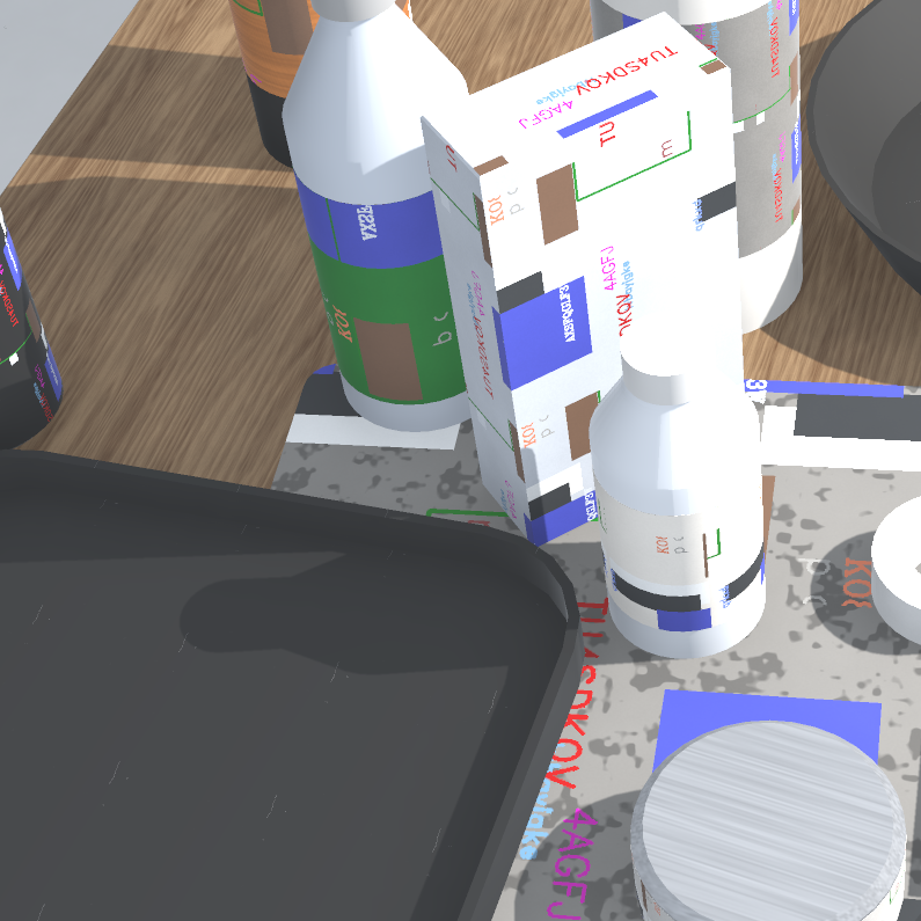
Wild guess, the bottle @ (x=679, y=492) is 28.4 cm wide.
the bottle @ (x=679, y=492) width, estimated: 5.4 cm
